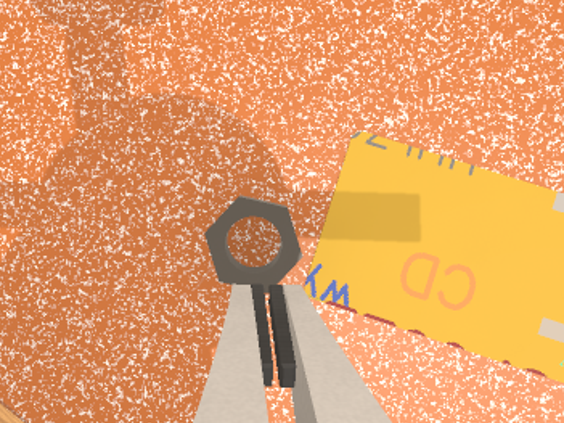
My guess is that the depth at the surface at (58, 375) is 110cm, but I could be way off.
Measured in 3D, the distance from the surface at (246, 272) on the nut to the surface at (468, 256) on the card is 7cm.
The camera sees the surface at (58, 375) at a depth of 22cm.
